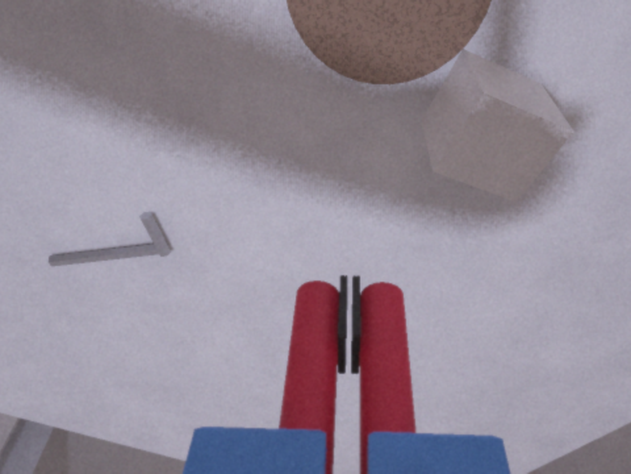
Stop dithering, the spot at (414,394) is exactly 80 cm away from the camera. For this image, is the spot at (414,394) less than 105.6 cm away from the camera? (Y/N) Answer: Y
